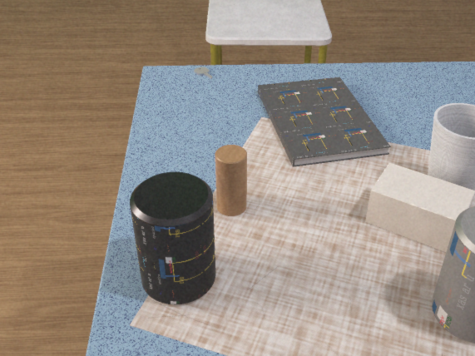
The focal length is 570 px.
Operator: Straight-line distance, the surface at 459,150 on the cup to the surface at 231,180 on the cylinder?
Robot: 24.8 cm
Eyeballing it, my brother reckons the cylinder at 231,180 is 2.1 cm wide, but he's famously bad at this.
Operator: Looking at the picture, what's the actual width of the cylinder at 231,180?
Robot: 3.4 cm
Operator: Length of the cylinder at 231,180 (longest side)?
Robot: 8.2 cm
